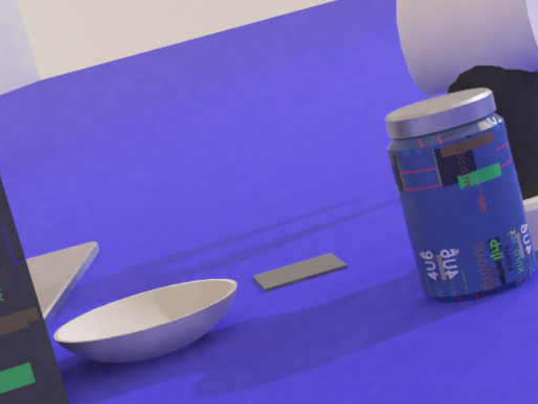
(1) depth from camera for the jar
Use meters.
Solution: 0.988
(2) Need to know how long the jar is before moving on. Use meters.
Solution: 0.126
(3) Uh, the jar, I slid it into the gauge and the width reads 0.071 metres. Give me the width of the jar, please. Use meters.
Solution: 0.071
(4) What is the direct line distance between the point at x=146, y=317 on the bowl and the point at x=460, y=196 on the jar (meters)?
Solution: 0.281
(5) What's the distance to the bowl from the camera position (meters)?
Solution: 1.193
